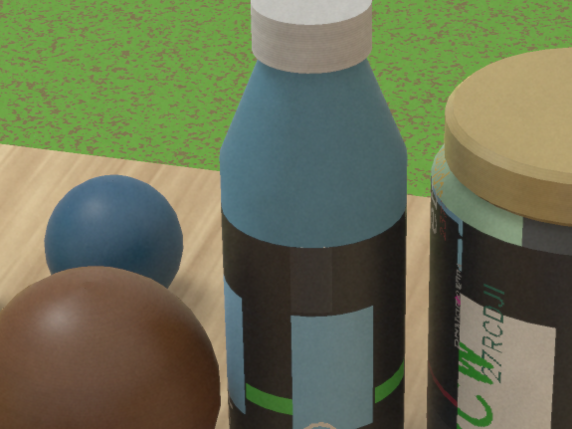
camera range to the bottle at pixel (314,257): 53.7 centimeters
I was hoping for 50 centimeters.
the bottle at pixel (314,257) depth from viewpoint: 53.7 centimeters
